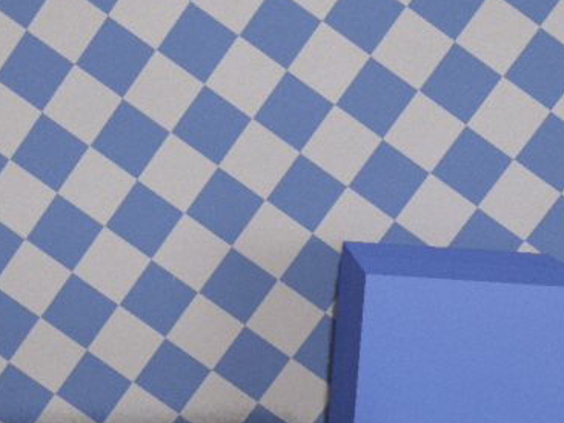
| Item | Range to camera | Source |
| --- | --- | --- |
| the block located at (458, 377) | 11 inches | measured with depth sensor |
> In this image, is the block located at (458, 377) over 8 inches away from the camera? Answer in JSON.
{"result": true}
